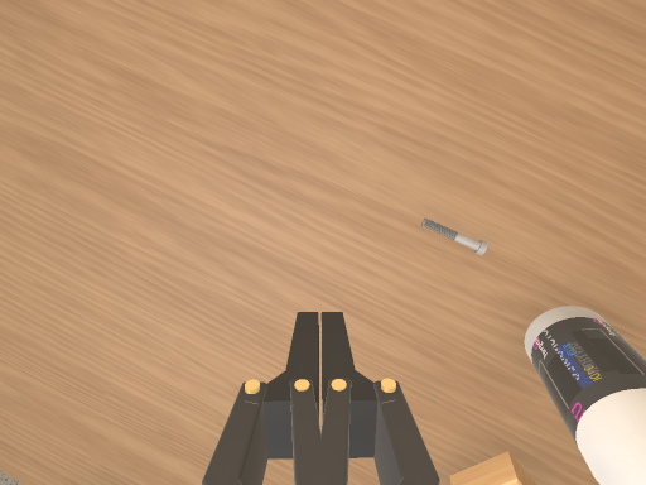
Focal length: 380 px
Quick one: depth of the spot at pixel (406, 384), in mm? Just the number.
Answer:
285
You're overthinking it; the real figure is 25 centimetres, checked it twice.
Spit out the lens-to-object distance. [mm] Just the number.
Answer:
250
